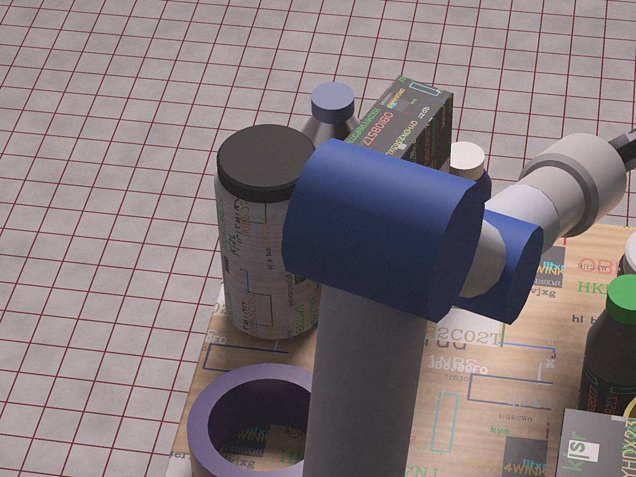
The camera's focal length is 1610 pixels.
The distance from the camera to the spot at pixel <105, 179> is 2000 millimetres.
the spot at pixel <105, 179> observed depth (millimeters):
2000
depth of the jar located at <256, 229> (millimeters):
977
